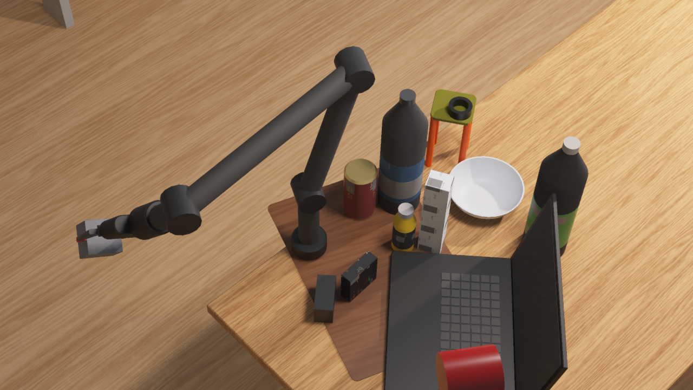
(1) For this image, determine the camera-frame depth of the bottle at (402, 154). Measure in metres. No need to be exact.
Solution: 2 m
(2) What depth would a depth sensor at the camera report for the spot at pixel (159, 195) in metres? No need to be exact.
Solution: 3 m
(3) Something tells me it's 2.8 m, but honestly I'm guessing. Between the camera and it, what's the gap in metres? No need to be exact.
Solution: 3 m
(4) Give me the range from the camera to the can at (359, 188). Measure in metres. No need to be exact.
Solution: 2.1 m
